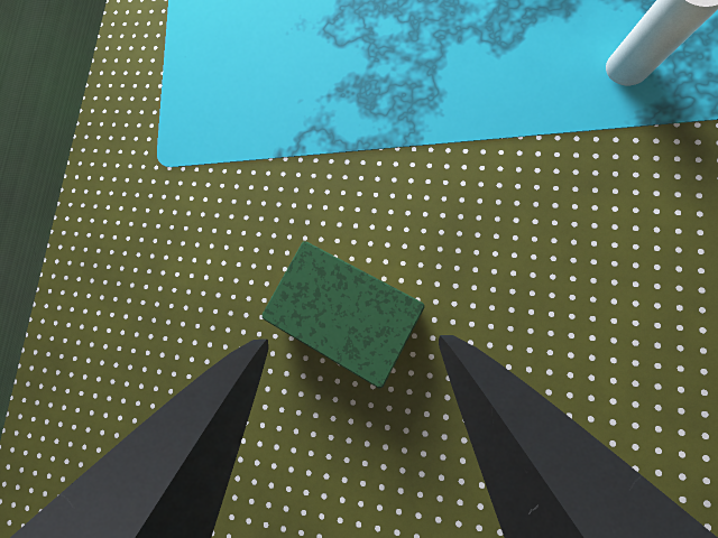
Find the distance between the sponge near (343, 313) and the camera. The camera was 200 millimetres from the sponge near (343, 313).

200 millimetres.

